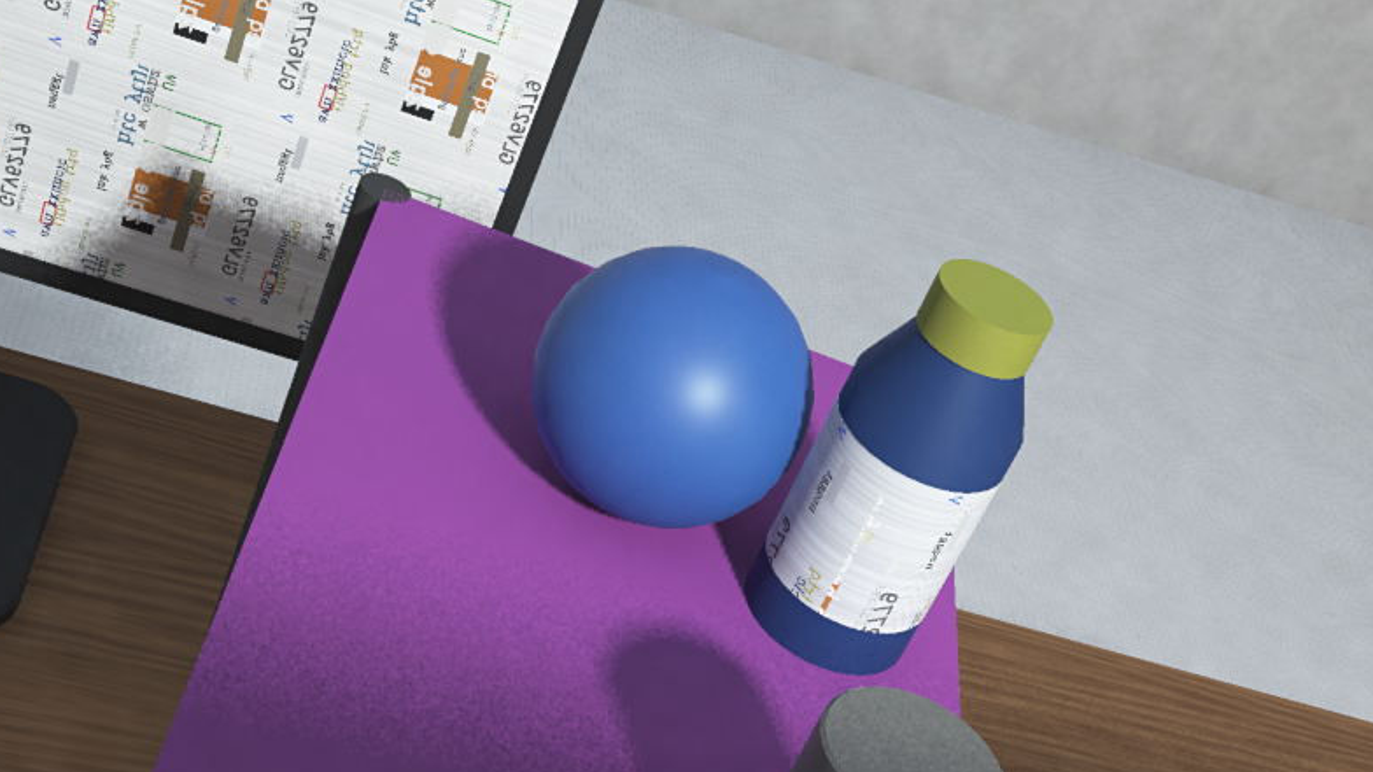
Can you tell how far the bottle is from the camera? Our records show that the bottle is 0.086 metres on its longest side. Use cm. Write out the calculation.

Physical span = 8.6 cm (given)
Edge pixels: (804, 658), (1006, 274)
Apparent span = √((1006 − 804)² + (658 − 274)²) = 434 px
Focal length ≈ 2250 px
Distance = focal length × physical span / apparent span = 2250 × 8.6 / 434 = 44.6 cm
